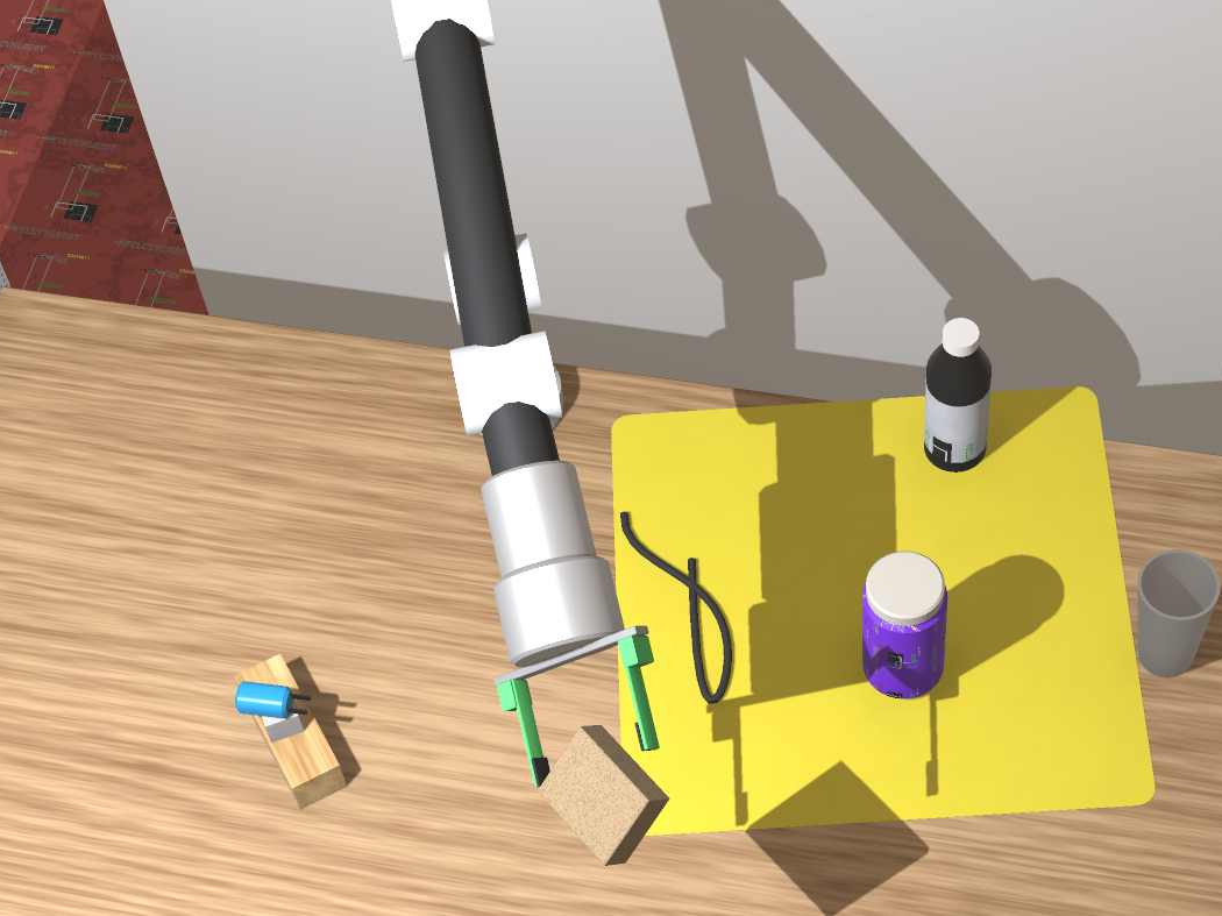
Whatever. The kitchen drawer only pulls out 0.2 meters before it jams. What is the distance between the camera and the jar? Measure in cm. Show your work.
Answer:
Physical size ≈ 6.5 cm
Edges: (862, 625), (945, 625)
Apparent size = 945 - 862 = 83 px
Focal length ≈ 2750 px
Depth = focal length × physical size / apparent size = 2750 × 6.5 / 83 = 215.4 cm
